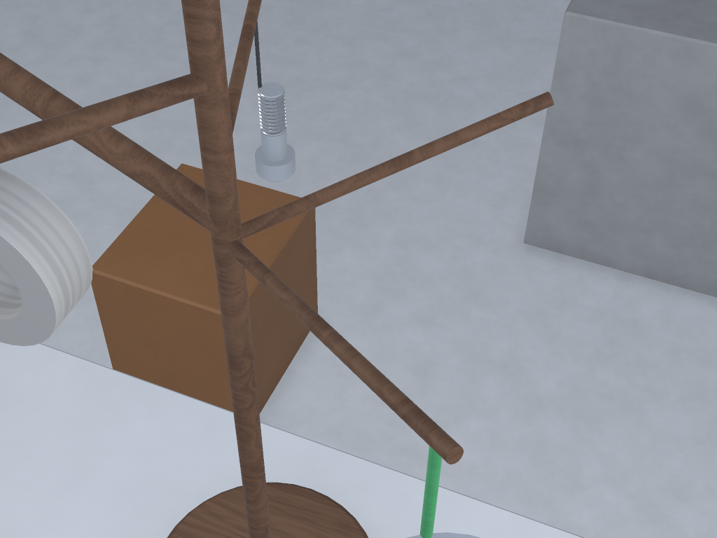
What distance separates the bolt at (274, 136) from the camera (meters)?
Somewhere near 0.445 metres.
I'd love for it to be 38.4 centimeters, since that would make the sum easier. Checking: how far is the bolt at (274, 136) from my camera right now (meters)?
The camera is 0.445 metres from the bolt at (274, 136).
